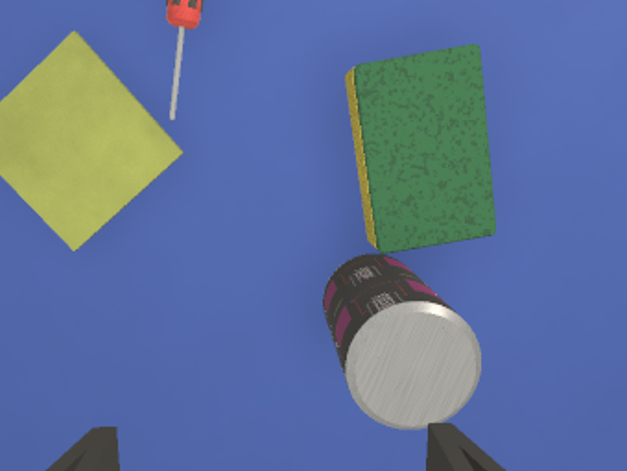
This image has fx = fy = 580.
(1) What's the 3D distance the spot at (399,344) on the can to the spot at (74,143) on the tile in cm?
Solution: roughly 23.4 centimetres
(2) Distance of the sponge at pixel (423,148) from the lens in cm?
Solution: roughly 34.4 centimetres
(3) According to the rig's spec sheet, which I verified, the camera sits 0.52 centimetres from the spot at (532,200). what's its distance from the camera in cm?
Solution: It looks closer to 39.7 centimetres, so I'd double-check that 0.52 centimetres.
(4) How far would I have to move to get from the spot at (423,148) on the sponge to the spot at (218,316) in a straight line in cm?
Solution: roughly 17.3 centimetres
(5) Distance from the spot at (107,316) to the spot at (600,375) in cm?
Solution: roughly 34.7 centimetres
